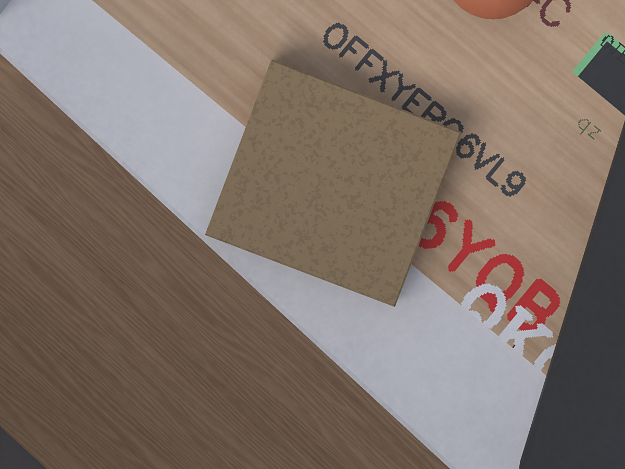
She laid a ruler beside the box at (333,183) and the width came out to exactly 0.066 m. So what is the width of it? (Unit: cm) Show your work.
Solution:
Real size = 6.6 cm (from the question)
Answer: 6.6 cm
